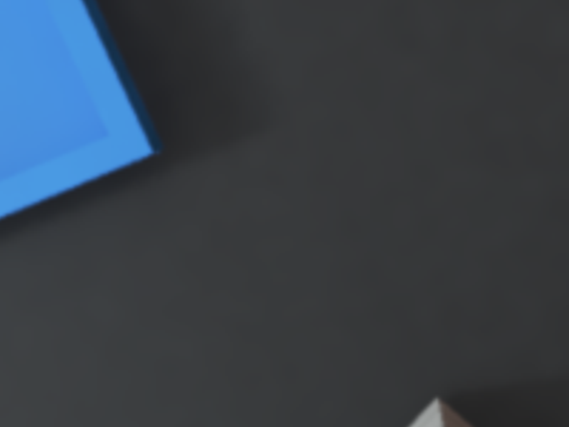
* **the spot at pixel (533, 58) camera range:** 7.9in
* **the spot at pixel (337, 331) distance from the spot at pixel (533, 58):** 2.5in
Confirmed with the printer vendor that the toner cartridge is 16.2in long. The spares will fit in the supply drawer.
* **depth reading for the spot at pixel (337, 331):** 8.3in
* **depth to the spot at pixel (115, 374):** 8.5in
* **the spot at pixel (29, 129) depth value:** 8.2in
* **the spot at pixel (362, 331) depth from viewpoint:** 8.3in
